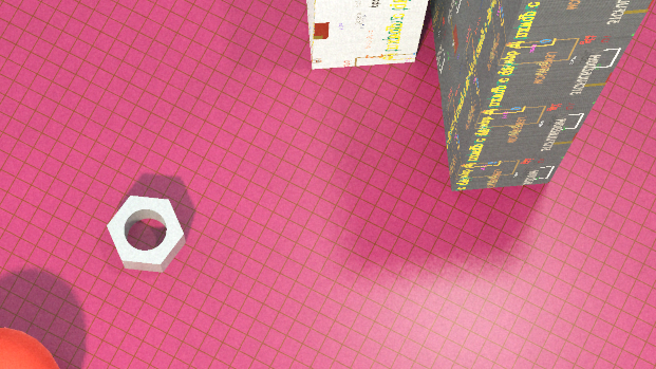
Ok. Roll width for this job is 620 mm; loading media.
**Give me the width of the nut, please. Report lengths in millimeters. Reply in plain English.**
The width across the nut works out to 37 mm.

